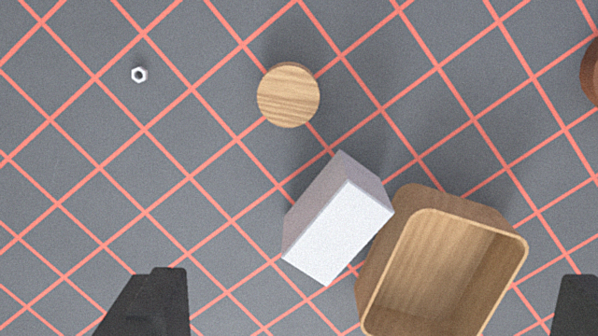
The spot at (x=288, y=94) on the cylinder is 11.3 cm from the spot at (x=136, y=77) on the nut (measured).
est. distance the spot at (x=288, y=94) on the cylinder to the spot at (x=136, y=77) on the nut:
11.3 cm
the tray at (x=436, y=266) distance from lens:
38.4 cm
